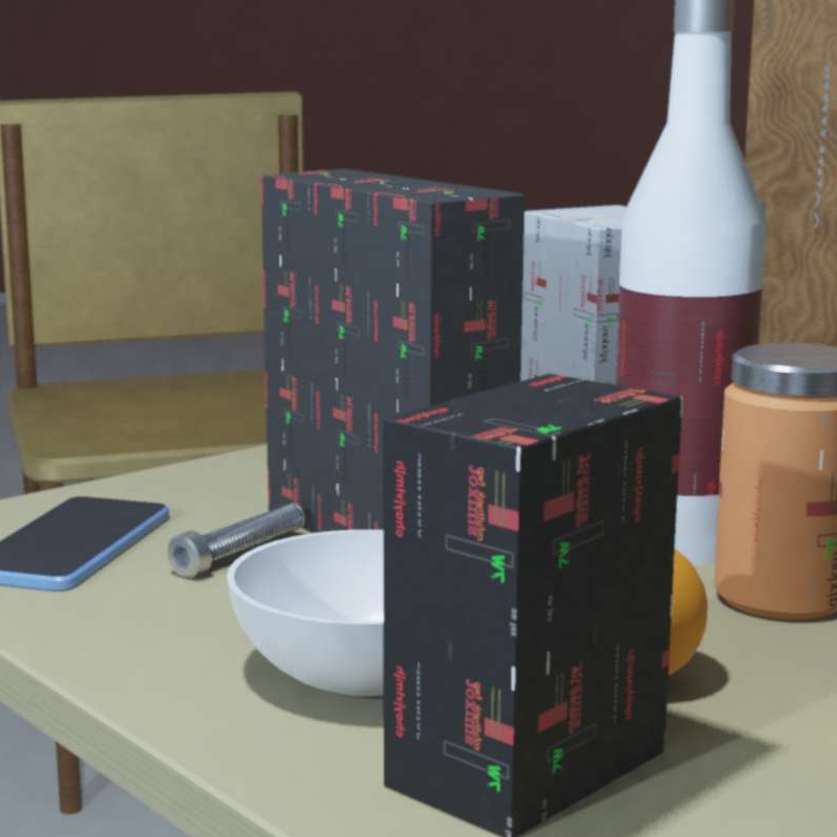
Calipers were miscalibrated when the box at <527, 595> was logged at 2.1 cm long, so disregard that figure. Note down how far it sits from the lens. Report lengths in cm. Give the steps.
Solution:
Physical size ~ 17.6 cm
Opposite edges: (532, 378), (532, 828)
Size in the image = 828 - 378 = 450 px
Focal length ~ 1610 px
Depth = focal length * physical size / size in the image = 1610 * 17.6 / 450 = 63.0 cm
